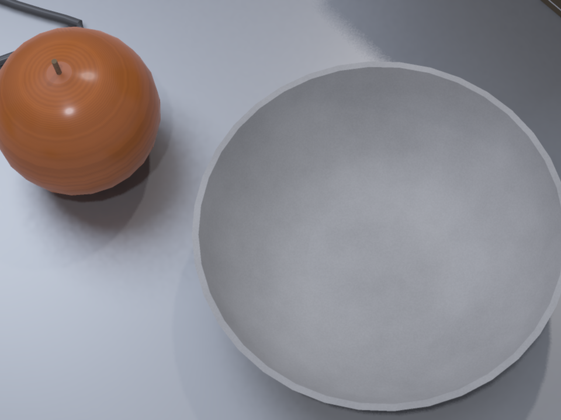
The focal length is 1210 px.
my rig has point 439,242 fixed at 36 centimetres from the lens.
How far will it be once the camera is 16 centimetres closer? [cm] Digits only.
20
